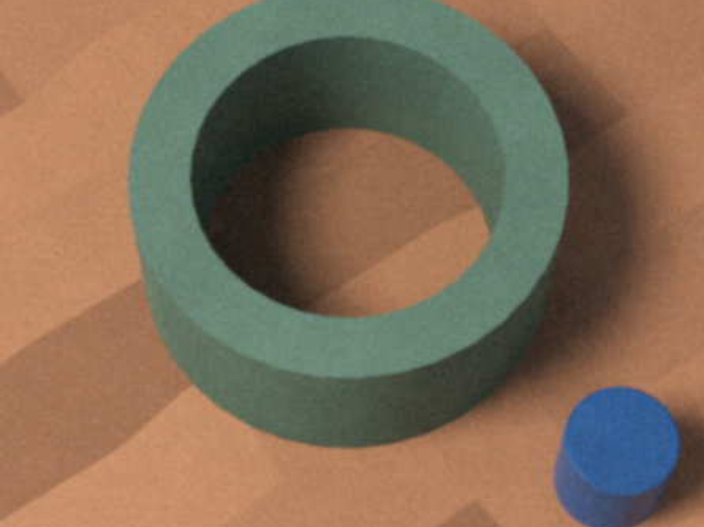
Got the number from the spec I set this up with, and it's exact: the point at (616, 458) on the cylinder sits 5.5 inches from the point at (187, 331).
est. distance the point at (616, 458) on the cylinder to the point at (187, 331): 5.5 inches
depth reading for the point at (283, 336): 26.1 inches
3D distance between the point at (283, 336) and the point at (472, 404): 3.3 inches
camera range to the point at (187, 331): 26.7 inches
